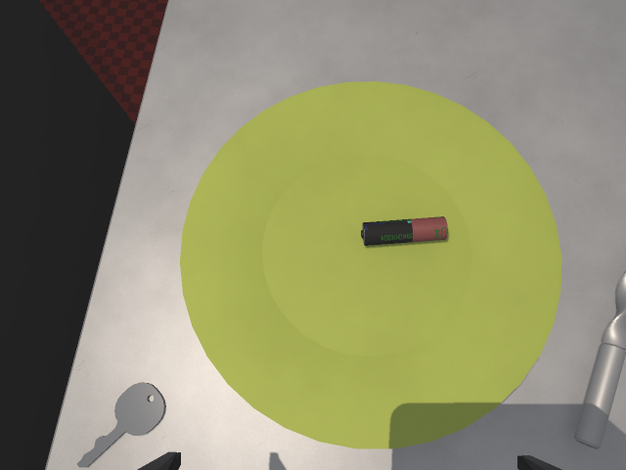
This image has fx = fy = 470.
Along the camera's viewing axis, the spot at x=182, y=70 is 34.6cm out.
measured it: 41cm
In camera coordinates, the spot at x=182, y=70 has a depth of 41cm.
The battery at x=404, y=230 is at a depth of 33.6cm.
